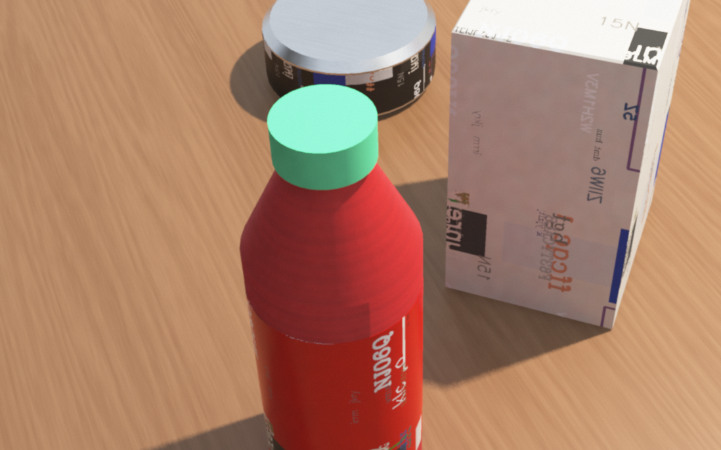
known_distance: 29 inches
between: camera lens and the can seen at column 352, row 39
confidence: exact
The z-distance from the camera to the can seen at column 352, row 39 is 29 inches.
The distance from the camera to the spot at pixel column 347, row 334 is 17.8 inches.
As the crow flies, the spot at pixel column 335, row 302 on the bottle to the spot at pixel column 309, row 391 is 2.2 inches.
